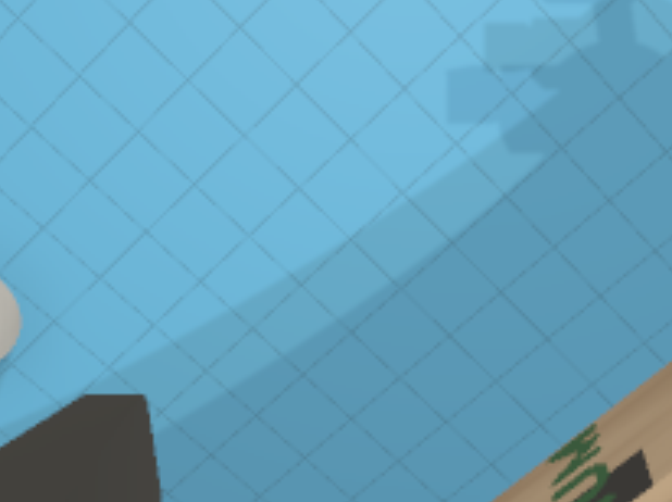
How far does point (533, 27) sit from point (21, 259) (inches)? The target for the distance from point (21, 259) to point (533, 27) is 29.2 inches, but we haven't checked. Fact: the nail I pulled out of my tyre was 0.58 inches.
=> A string stretched from point (21, 259) to point (533, 27) would measure 17.4 inches.
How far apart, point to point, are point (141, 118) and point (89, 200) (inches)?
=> Between point (141, 118) and point (89, 200), the distance is 3.2 inches.
